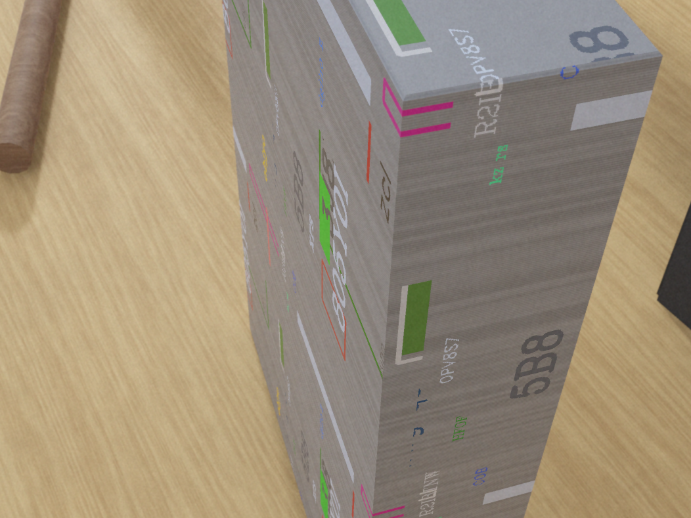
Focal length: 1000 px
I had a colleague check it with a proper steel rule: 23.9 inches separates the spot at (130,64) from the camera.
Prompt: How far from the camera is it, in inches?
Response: 23.9 inches

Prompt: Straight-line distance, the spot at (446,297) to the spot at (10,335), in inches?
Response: 12.4 inches

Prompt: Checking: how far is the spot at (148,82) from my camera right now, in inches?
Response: 23.4 inches

